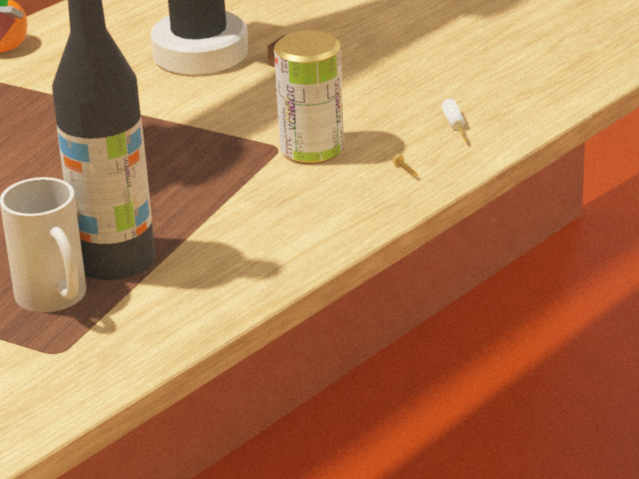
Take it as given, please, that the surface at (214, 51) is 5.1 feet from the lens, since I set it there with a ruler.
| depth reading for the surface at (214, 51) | 5.1 feet |
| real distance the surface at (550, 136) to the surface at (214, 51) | 1 foot |
